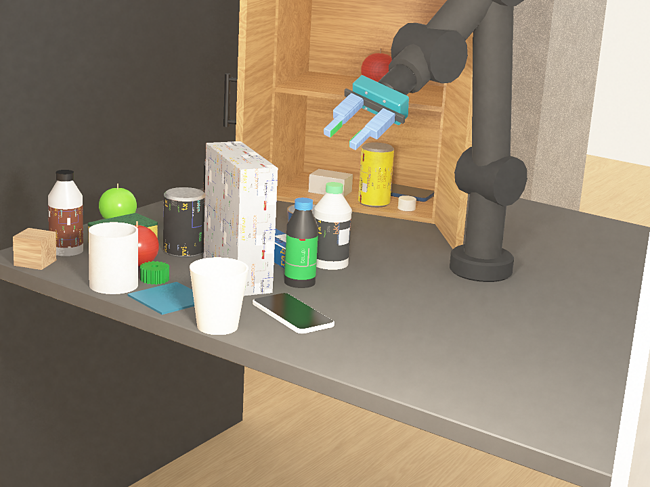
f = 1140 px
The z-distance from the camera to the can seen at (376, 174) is 2.3 metres.
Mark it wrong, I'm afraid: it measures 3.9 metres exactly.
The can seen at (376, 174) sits 3.9 metres from the camera.
